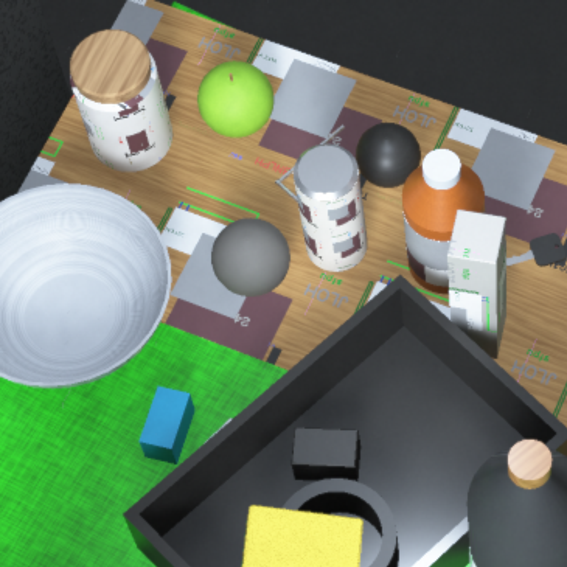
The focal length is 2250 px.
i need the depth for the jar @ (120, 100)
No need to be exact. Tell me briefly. About 187 centimetres from the camera.
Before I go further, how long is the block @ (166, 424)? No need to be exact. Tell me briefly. 6 centimetres end to end.
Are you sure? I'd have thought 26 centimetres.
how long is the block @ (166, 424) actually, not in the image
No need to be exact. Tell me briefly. 6 centimetres.
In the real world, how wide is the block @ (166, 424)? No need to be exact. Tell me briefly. Approximately 3 centimetres.
